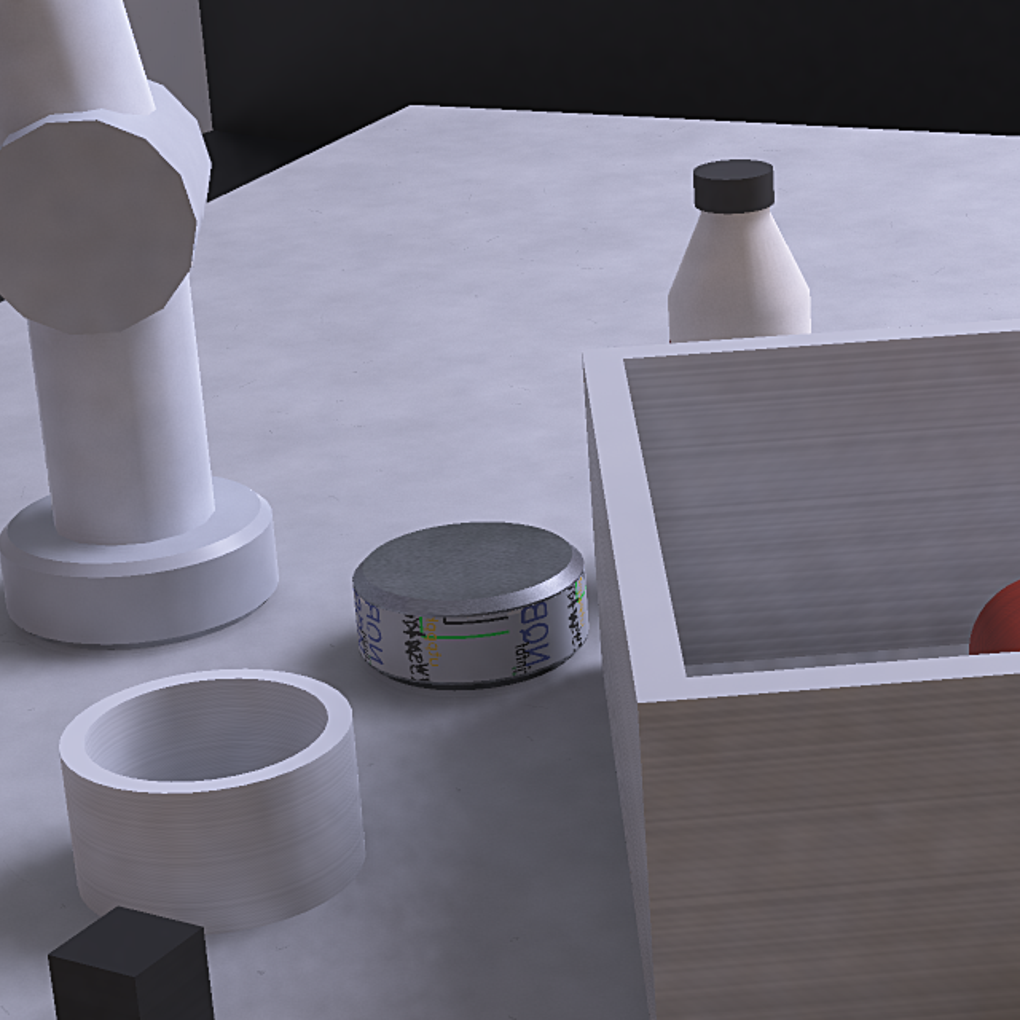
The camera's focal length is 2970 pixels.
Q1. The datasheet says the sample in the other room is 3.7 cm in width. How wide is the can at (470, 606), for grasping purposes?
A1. 8.3 cm

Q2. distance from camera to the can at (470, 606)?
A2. 105 cm

